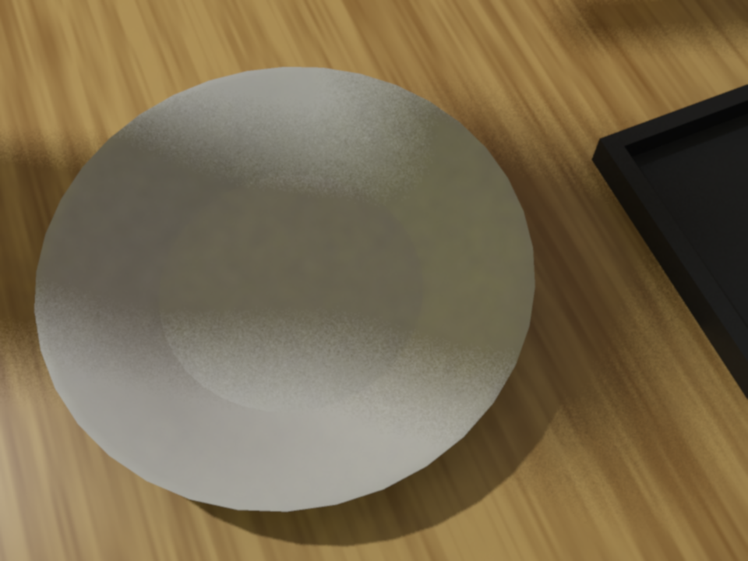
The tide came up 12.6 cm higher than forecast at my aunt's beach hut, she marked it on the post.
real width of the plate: 16.2 cm
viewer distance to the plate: 30 cm
